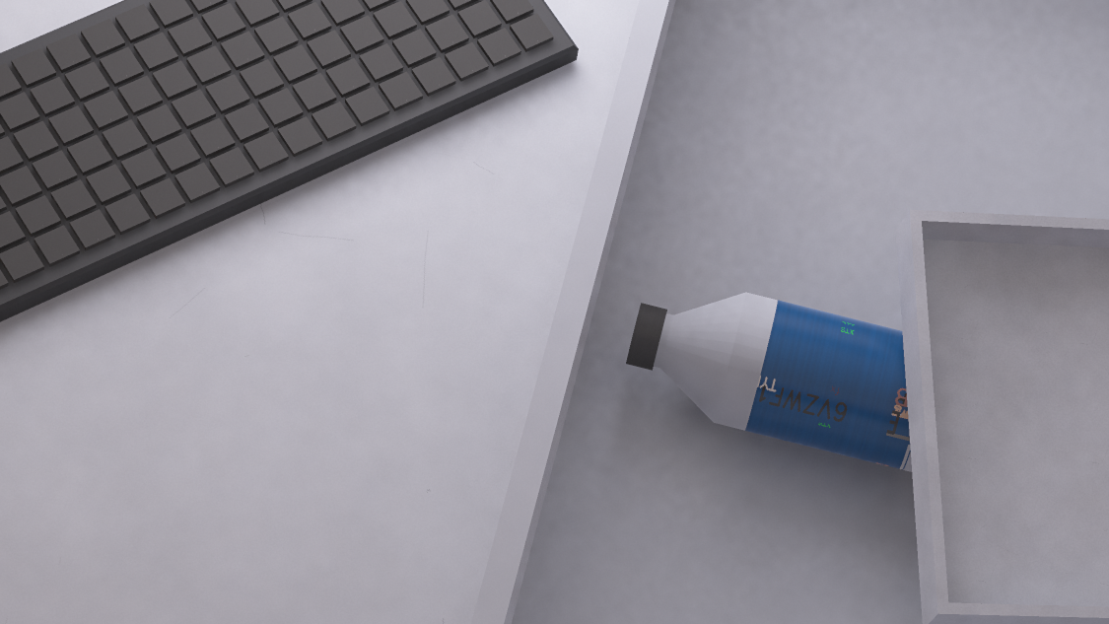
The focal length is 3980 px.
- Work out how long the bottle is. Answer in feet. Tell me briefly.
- The true length of the bottle, not its pixel size, is 0.4 feet.
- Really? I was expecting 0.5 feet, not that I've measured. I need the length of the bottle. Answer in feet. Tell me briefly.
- The overall length of the bottle works out to 0.4 feet.
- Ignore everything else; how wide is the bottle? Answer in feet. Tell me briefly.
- Measured across, the bottle comes to 0.2 feet.
